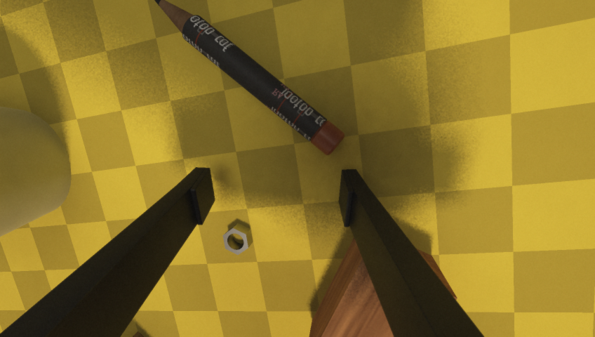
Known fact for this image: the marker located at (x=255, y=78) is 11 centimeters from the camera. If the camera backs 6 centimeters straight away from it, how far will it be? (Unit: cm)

17

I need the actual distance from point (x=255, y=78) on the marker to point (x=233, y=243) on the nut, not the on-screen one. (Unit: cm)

8.4

